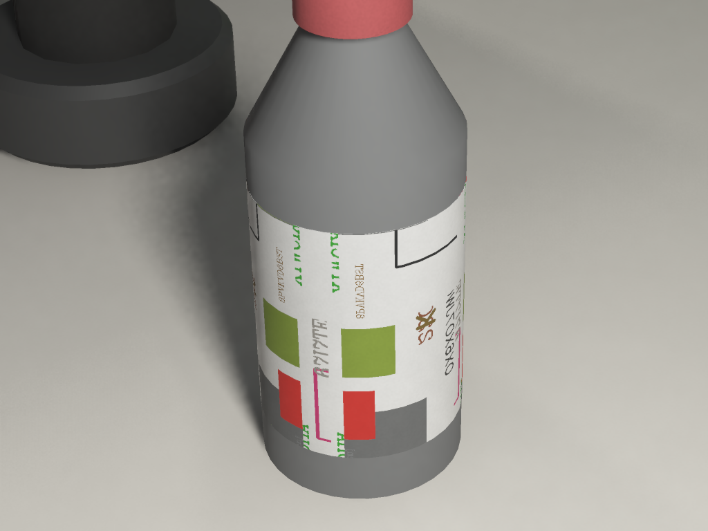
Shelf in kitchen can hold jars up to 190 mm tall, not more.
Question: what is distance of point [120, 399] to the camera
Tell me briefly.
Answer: About 490 mm from the camera.

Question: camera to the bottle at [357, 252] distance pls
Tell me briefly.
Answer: Around 404 mm.

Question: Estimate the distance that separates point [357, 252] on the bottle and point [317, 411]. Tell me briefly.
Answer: I'd say 54 mm.

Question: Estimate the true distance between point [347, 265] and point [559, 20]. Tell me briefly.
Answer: I'd say 332 mm.

